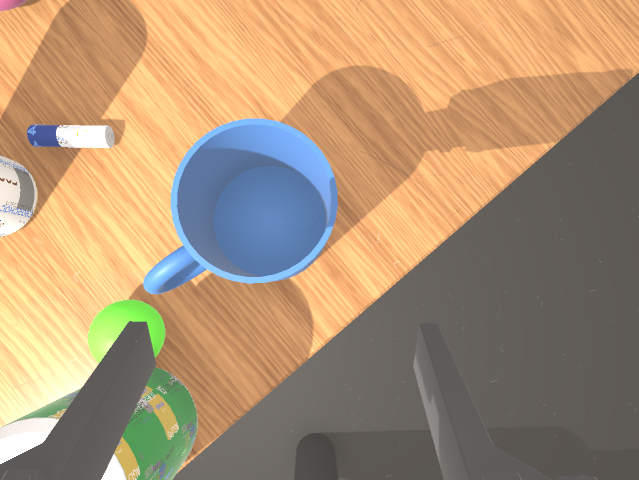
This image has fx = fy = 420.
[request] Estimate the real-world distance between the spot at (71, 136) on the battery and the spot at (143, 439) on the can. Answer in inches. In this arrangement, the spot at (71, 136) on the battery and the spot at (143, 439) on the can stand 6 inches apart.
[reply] 6 inches
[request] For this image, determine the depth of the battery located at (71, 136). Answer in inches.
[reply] 8 inches
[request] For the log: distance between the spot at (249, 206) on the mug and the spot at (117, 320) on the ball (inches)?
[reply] 3 inches
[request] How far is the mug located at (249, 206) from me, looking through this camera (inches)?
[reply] 9 inches
